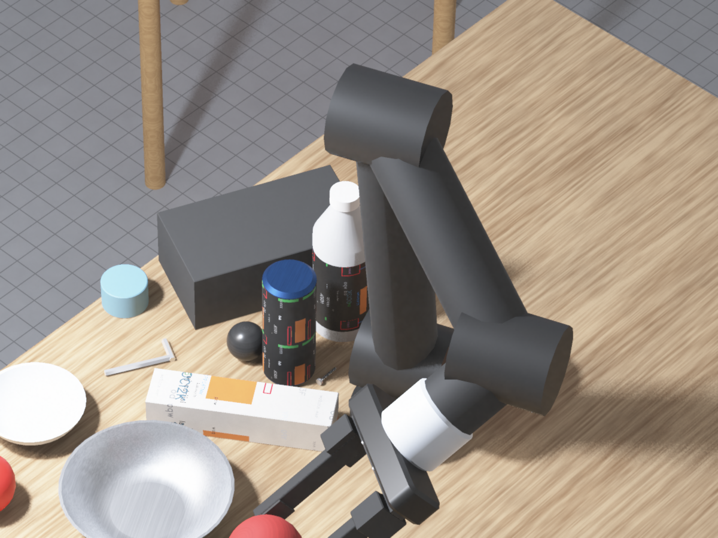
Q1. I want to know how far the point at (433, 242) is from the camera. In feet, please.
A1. 9 ft.

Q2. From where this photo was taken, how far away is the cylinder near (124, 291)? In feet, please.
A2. 10.7 ft.

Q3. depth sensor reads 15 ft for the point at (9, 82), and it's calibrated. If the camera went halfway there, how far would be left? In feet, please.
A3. 7.5 ft.

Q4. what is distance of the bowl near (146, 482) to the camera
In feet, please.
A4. 10.4 ft.

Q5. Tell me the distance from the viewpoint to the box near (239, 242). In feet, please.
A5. 10.8 ft.

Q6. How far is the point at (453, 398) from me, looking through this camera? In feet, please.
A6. 9.2 ft.

